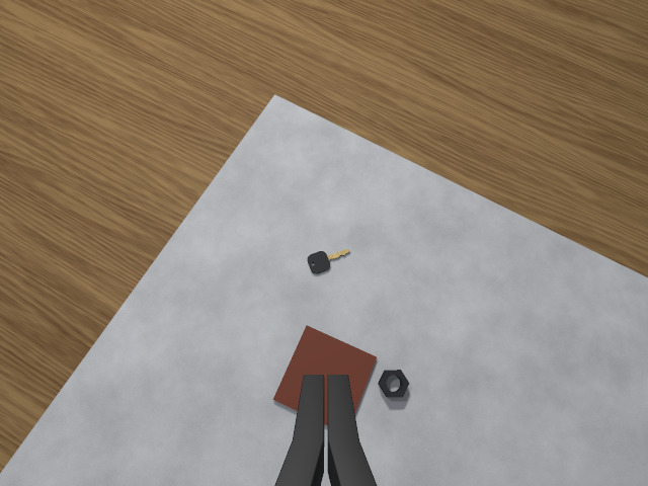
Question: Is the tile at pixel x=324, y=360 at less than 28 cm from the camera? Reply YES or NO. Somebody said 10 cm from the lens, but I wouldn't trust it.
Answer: NO

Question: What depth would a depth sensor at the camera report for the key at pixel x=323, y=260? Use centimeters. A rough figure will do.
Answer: 44

